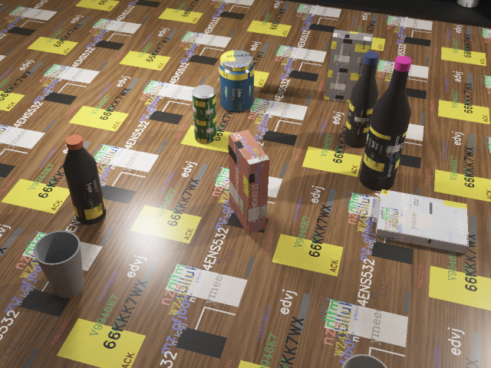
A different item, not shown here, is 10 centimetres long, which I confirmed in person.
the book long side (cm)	17.5
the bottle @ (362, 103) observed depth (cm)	127.9
